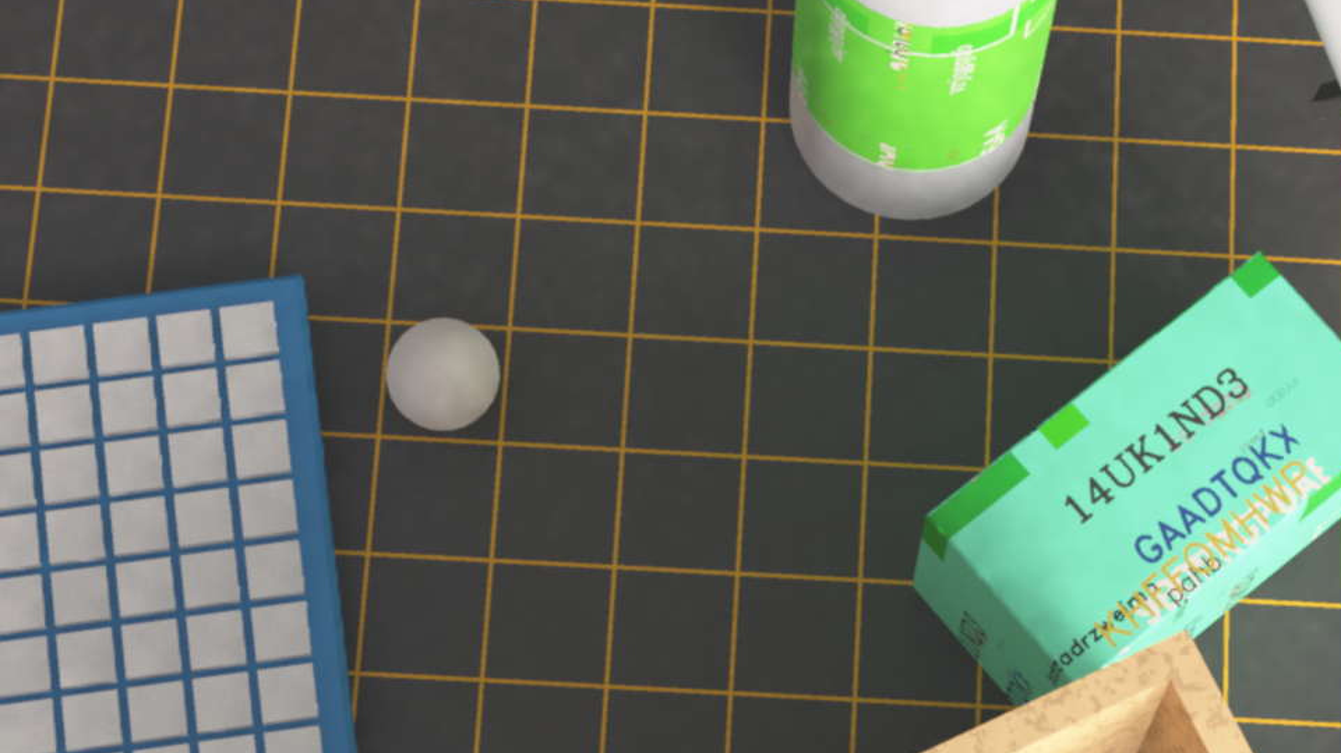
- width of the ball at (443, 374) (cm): 3.3
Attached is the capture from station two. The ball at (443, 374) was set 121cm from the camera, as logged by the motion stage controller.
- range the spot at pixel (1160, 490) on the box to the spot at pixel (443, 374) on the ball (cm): 21.8
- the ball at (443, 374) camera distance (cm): 121
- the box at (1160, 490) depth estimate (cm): 116.5
